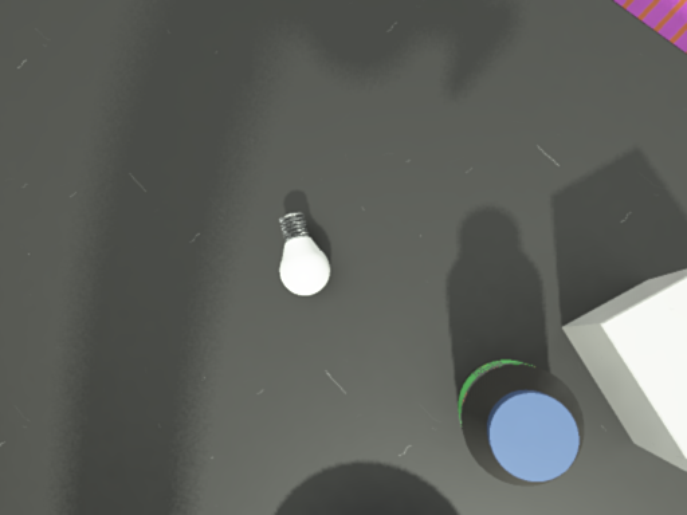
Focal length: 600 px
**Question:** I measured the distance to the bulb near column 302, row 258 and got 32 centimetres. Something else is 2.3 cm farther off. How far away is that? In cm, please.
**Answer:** Going by the figure you gave, it's 34.3 cm.

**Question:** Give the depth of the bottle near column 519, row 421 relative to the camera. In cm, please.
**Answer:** The depth is 22 cm.

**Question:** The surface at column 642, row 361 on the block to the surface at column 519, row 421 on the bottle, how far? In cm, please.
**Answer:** It comes to 5.9 cm.

